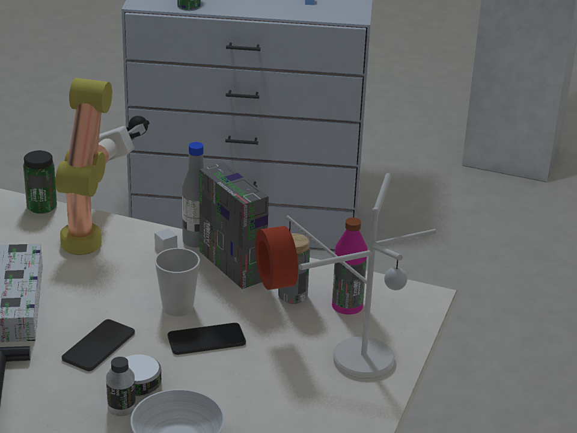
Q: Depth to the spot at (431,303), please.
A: ~8.5 ft
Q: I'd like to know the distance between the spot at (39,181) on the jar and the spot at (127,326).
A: ~1.6 ft
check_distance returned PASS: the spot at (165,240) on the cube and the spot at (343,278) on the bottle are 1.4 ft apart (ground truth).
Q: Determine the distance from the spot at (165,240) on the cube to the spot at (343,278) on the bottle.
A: 1.4 ft
